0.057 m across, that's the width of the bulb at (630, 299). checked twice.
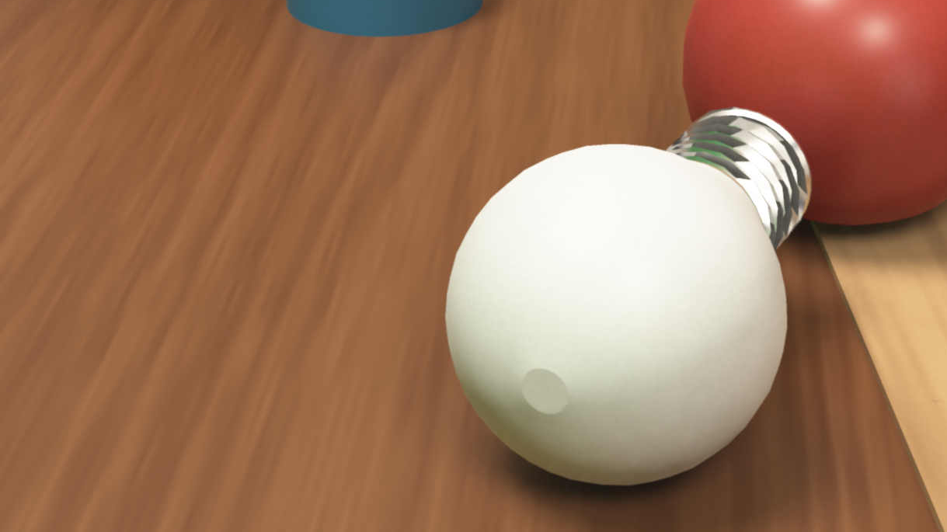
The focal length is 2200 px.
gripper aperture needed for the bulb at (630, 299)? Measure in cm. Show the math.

True size ≈ 5.7 cm (from the question)
There's nothing to calculate: the width is 5.7 cm.
